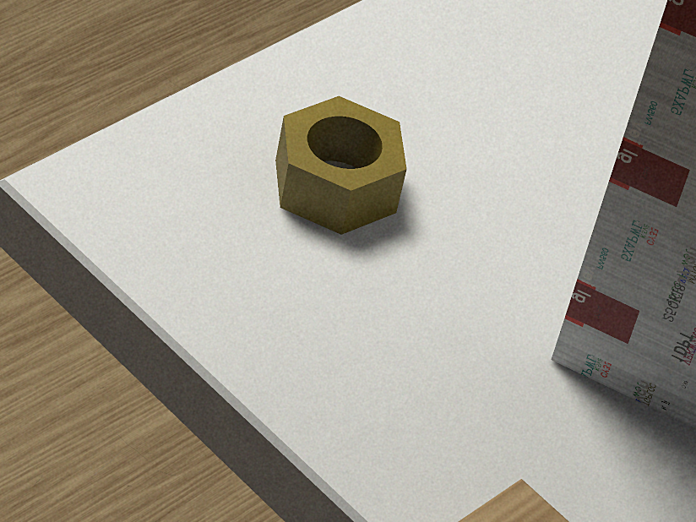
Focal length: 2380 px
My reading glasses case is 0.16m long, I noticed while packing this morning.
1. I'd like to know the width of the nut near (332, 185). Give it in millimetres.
Maybe 42 mm.
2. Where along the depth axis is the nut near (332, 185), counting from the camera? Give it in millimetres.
Close to 755 mm.
